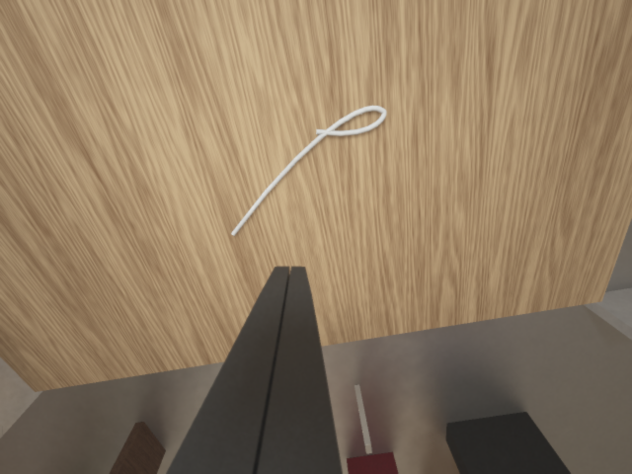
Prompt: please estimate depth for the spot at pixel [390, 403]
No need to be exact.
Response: about 1.87 meters

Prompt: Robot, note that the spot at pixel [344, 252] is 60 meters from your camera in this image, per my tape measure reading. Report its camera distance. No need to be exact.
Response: About 0.43 meters, going by the photo. Is 60 meters a typo?

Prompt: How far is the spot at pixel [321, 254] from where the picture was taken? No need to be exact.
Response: about 0.43 meters

